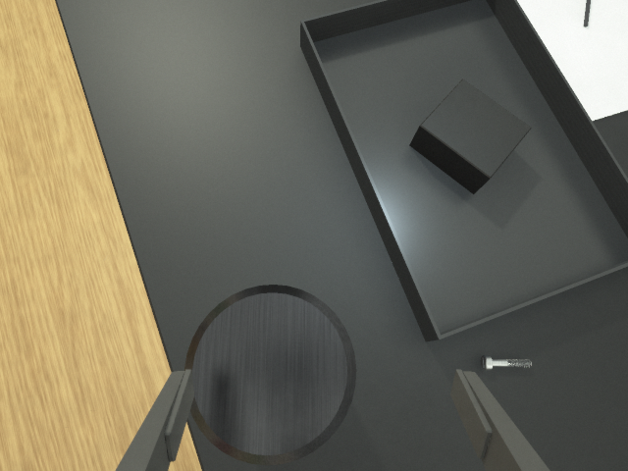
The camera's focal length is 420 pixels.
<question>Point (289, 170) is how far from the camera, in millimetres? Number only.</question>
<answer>314</answer>
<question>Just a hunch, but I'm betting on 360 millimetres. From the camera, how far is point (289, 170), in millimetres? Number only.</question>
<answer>314</answer>
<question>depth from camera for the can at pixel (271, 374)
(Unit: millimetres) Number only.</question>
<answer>155</answer>
